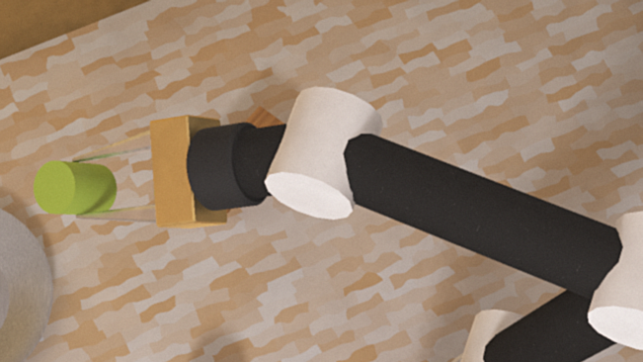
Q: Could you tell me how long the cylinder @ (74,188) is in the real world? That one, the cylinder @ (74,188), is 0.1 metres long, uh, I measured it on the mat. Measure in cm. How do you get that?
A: Physical size = 10.0 cm, as given
There's nothing to calculate: the length is 10.0 cm.
